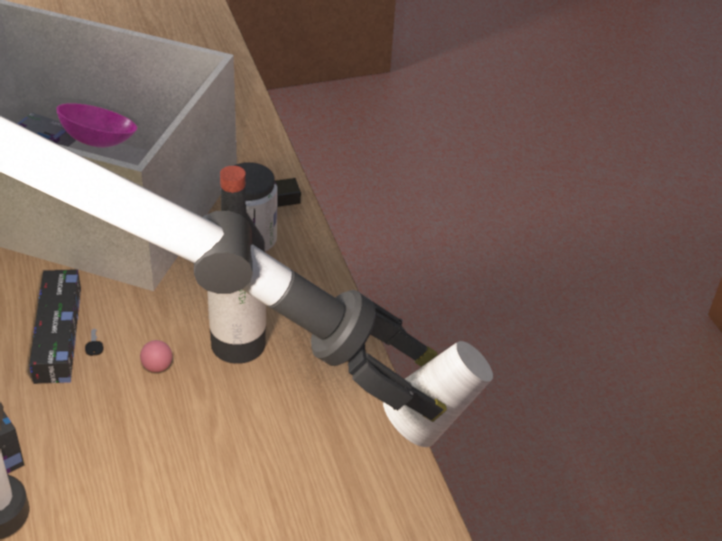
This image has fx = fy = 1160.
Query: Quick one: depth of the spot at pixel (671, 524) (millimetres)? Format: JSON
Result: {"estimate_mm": 2433}
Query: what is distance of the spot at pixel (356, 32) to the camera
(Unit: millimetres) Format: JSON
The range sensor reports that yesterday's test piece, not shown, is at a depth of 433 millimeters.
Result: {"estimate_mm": 3462}
